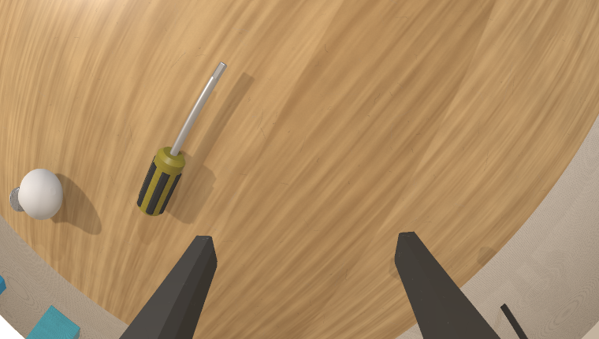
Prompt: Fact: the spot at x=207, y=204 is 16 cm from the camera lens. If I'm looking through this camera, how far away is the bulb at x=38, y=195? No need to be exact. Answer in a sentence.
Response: Measured from the camera, the bulb at x=38, y=195 is 13 cm away.

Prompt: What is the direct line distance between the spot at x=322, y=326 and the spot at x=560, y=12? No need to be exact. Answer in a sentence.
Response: The segment joining the spot at x=322, y=326 and the spot at x=560, y=12 has a length of 30 cm.

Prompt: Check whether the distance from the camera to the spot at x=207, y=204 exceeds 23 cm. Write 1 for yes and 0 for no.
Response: 0

